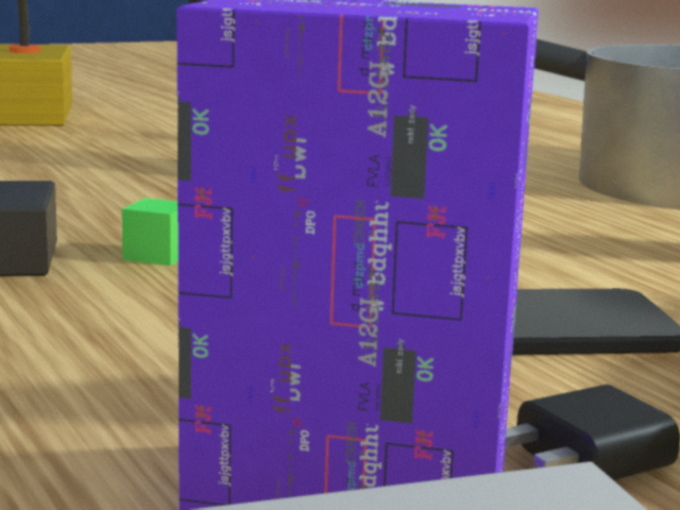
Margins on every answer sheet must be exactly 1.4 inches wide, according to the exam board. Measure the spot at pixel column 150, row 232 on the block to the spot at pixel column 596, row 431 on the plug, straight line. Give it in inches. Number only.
12

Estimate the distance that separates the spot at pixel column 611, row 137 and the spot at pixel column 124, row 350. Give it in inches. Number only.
17

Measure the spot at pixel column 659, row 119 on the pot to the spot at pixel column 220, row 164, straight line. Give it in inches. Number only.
21

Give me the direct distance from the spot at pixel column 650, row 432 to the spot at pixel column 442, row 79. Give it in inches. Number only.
6

